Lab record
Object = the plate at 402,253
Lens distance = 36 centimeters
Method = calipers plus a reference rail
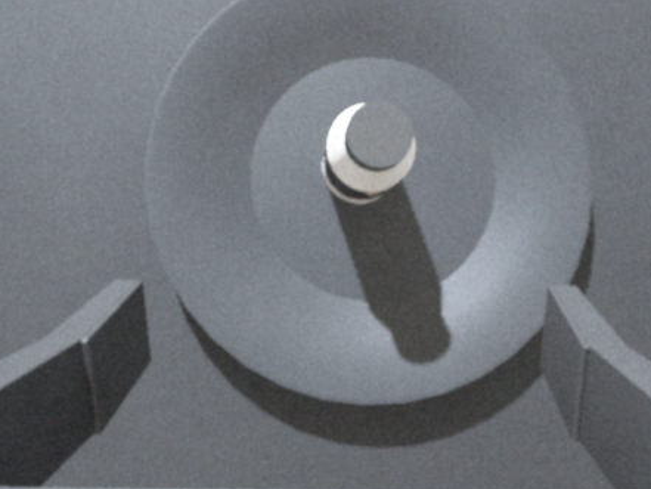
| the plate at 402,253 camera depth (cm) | 36 |
